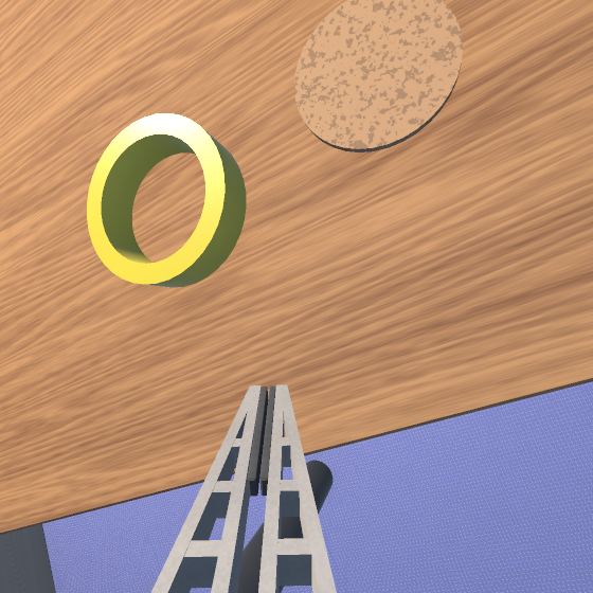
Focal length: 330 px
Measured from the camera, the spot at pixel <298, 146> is 190 mm away.
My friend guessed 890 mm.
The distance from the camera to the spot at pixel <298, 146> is 190 mm.
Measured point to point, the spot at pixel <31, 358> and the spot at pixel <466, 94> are 335 mm apart.
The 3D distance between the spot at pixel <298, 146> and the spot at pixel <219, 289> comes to 95 mm.
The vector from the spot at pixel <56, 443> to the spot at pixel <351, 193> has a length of 268 mm.
